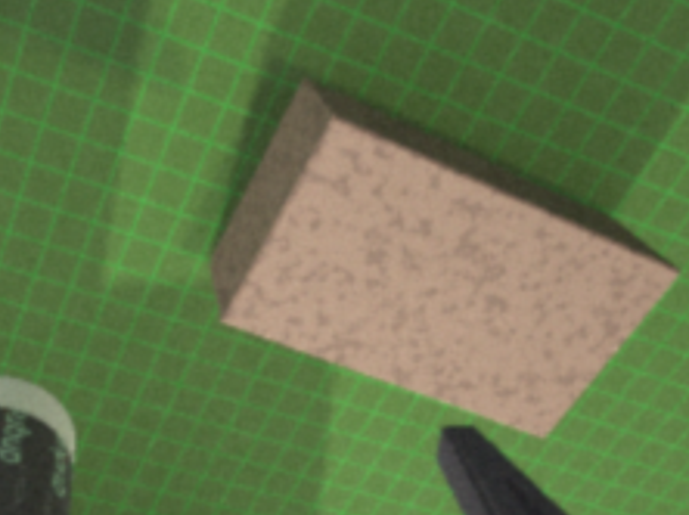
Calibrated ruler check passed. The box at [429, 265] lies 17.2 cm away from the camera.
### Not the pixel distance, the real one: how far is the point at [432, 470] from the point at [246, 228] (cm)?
9.8 cm

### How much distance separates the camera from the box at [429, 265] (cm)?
17.2 cm

